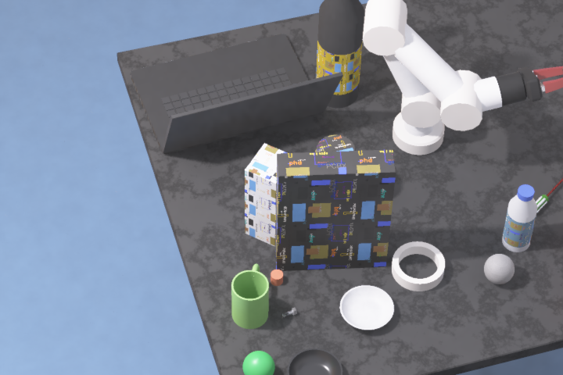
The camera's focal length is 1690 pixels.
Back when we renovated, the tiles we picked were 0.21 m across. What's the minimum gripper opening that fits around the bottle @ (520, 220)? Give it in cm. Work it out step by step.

Distance: about 313.6 cm
Edge pixels: (507, 215), (534, 221)
Span in pixels = sqrt((534 - 507)^2 + (221 - 215)^2) = 28 px
Actual span = distance * span in pixels / focal length = 313.6 * 28 / 1690 = 5.2 cm
